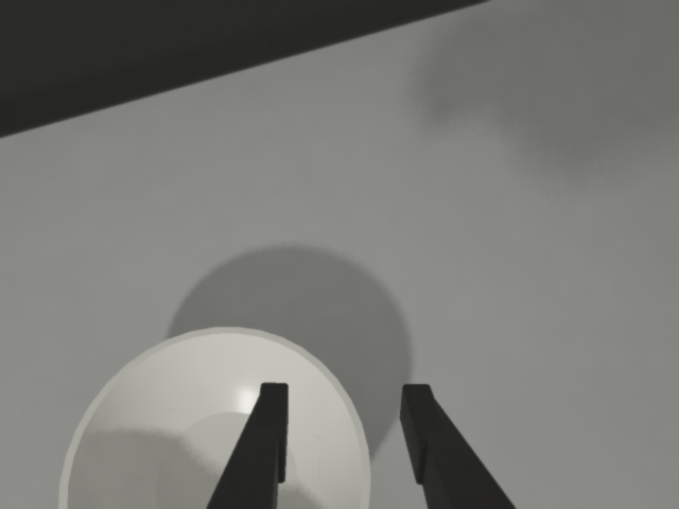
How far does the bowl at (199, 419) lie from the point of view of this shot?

Approx. 225 millimetres

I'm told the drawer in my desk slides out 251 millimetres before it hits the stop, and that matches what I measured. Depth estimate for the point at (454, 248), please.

Approx. 291 millimetres

